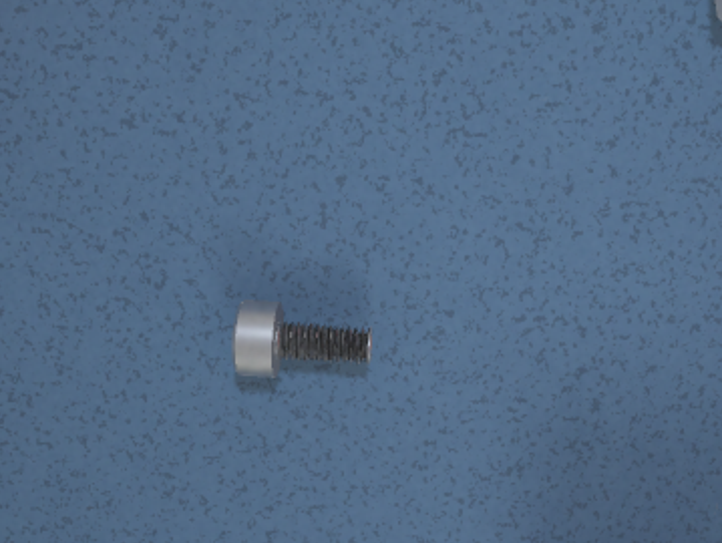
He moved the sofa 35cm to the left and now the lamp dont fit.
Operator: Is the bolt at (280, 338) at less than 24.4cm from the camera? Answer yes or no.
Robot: yes
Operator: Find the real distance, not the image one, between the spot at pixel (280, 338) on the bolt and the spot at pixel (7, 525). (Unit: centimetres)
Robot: 9.8cm
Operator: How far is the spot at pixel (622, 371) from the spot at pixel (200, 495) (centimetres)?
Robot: 11.9cm
